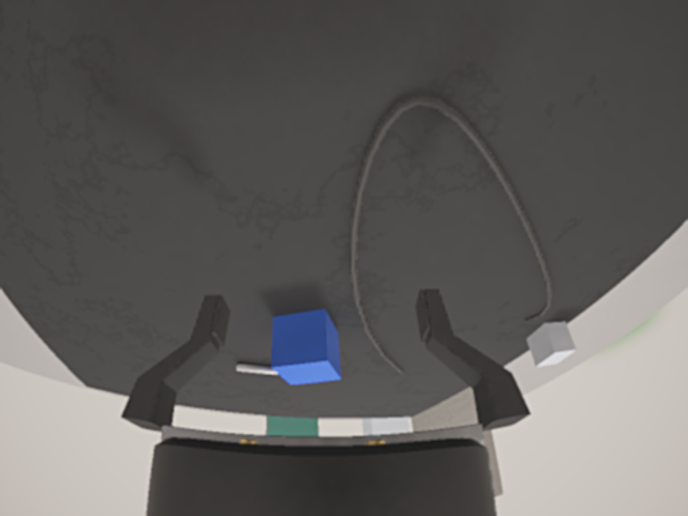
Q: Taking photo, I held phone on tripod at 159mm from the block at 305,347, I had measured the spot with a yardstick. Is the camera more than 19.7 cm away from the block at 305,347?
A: No.
